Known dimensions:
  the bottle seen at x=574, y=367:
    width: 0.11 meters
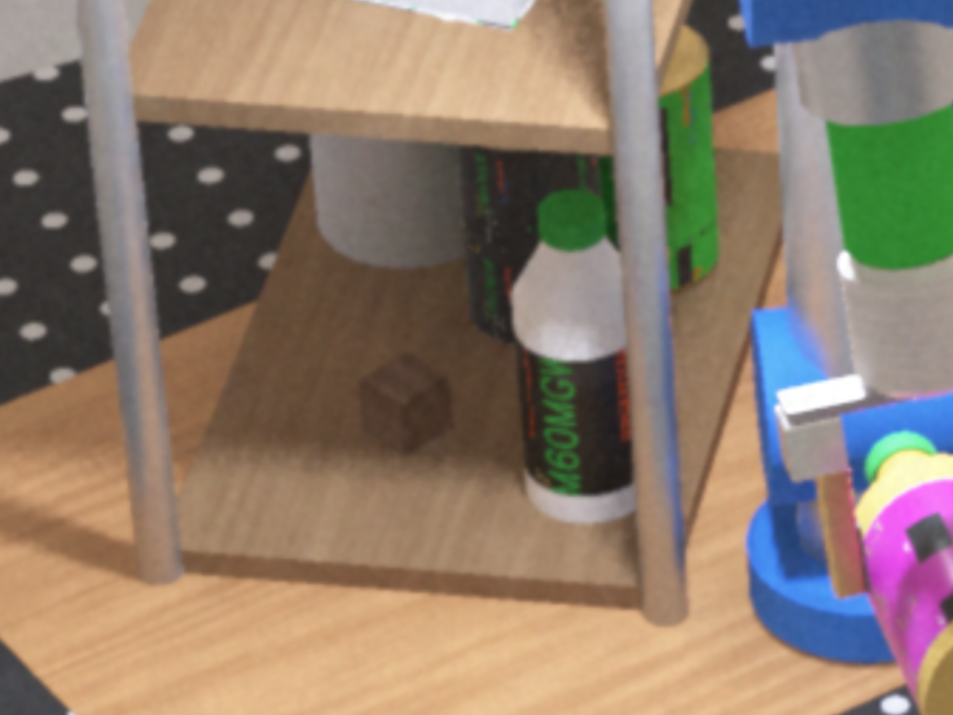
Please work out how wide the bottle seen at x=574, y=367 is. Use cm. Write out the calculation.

Physical size ≈ 11.0 cm (from the question)
There's nothing to calculate: the width is 11.0 cm.
